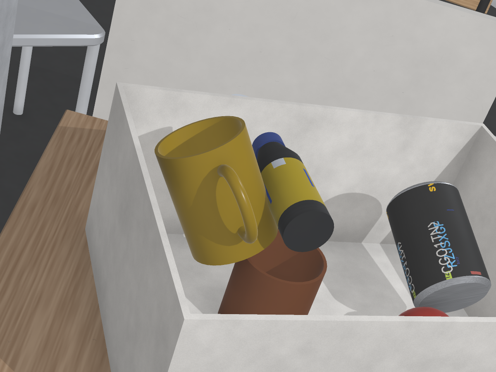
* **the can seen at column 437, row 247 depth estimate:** 78 cm
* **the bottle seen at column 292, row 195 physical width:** 4 cm
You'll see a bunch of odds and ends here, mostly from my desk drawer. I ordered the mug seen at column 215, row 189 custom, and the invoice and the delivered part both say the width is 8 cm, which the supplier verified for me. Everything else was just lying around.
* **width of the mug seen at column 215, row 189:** 8 cm
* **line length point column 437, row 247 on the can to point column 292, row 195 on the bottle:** 17 cm
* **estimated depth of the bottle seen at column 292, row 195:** 73 cm
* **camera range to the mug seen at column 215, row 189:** 71 cm
